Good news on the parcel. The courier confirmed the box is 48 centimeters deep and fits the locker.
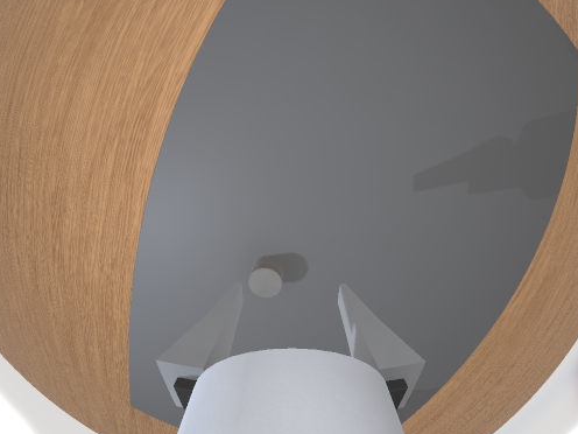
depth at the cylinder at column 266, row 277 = 30.8 centimeters
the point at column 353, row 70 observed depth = 27.8 centimeters
